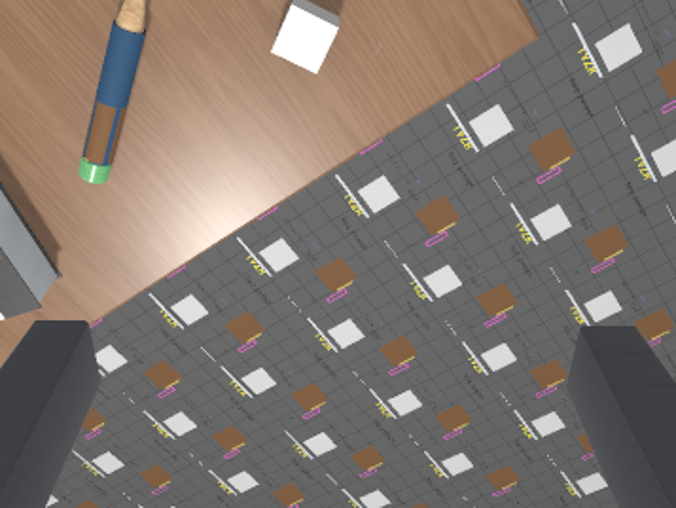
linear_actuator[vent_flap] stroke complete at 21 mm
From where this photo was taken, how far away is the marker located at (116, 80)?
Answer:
306 mm.
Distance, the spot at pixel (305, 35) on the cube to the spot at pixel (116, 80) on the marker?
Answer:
92 mm.
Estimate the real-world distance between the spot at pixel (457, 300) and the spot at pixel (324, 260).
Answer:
279 mm.
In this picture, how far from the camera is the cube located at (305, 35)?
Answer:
288 mm.
